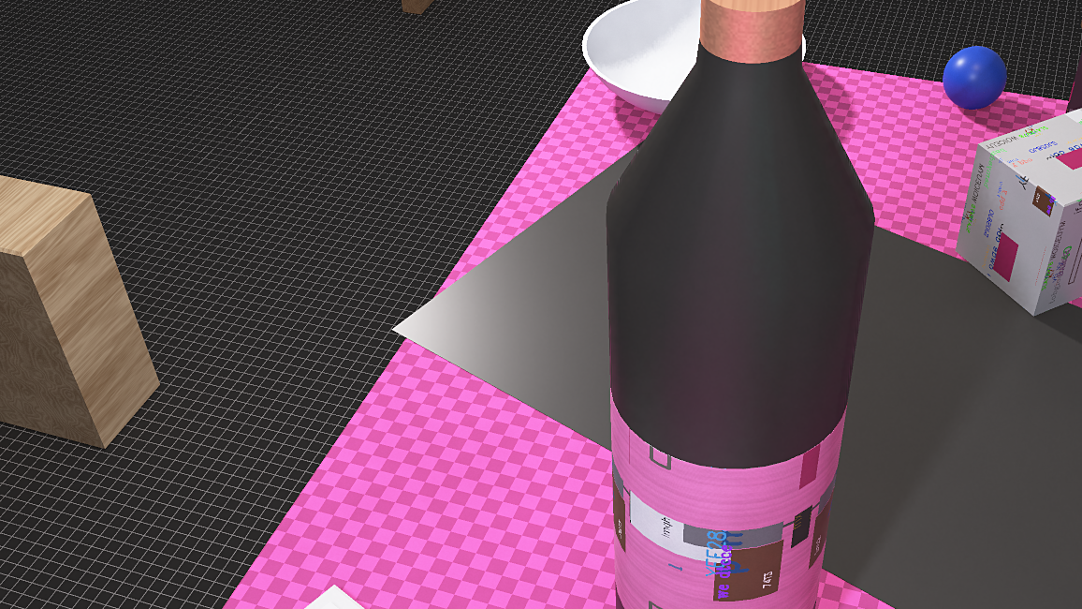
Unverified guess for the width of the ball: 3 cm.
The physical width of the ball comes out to 4 cm.
